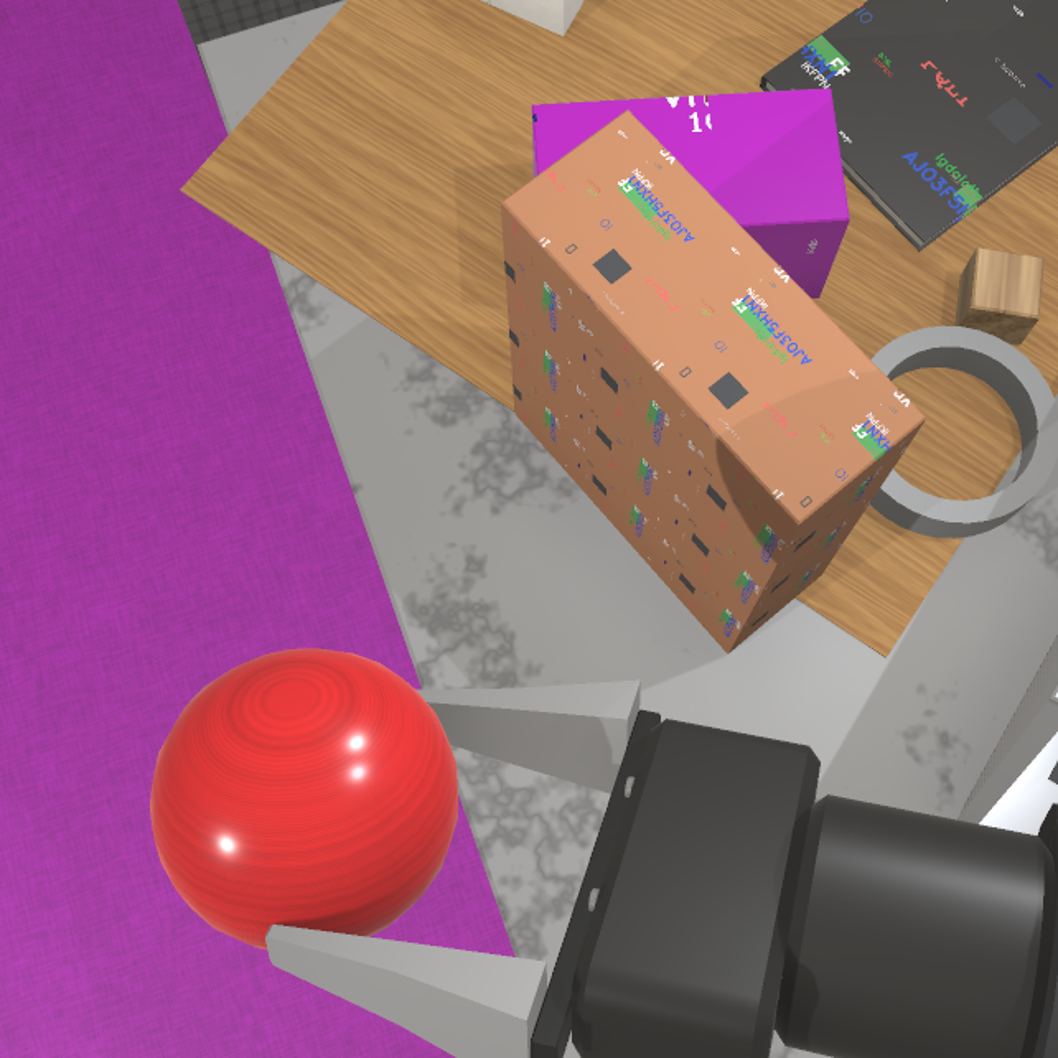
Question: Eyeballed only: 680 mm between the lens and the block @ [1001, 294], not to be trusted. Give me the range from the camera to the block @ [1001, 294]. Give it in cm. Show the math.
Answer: Real span ≈ 3.7 cm
Endpoints: (959, 290), (1041, 303)
Span in the image = √((1041 − 959)² + (303 − 290)²) = 83 px
Focal length ≈ 1450 px
Distance from the camera = focal length × real span ÷ span in the image = 1450 × 3.7 ÷ 83 = 64.6 cm
